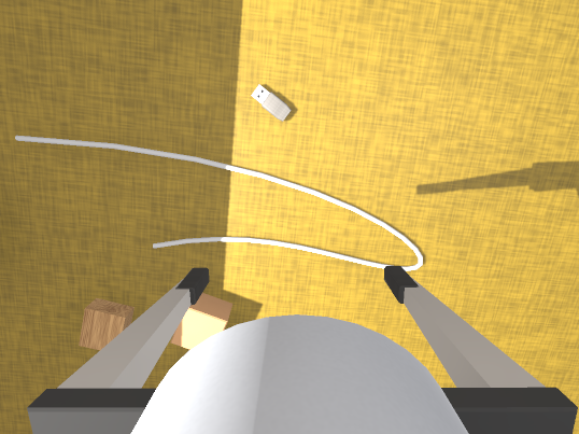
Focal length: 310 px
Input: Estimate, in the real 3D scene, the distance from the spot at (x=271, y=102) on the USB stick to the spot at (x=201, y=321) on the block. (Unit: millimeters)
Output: 208 mm or so.
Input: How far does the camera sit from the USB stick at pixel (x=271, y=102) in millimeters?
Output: 269 mm.
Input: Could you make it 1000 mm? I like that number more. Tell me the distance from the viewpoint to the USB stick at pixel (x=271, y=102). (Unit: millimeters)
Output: That's 269 mm.
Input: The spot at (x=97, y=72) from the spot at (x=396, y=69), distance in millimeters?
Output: About 260 mm apart.
